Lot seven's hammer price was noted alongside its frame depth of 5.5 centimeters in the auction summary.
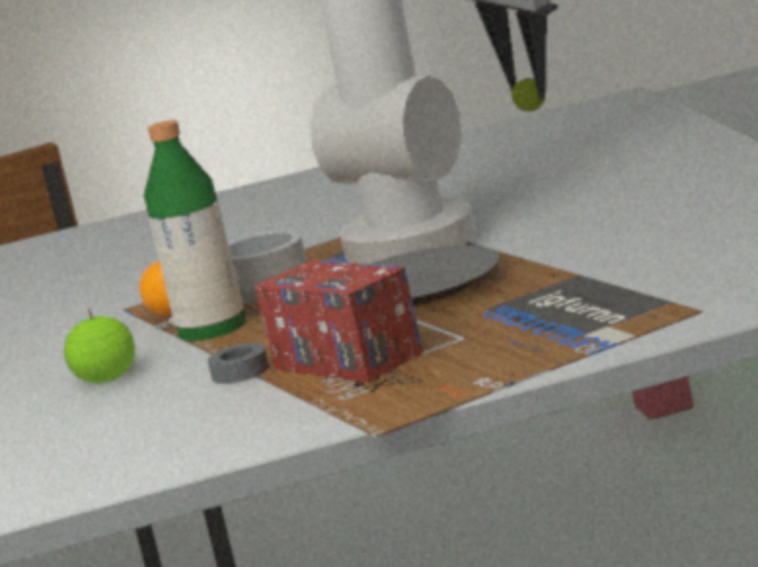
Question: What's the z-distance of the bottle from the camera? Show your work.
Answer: Actual size ≈ 6.8 cm
Endpoints: (153, 238), (221, 221)
Size in pixels = √((221 - 153)² + (238 - 221)²) = 70 px
Focal length ≈ 2120 px
Distance from the camera = focal length × actual size / size in pixels = 2120 × 6.8 / 70 = 205.9 cm
